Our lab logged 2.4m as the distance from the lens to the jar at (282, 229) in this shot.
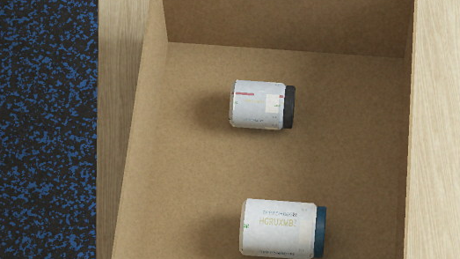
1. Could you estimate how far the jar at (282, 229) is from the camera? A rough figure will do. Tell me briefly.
2.4m, going by the figure you gave.
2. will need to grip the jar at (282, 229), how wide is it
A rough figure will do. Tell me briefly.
0.1m
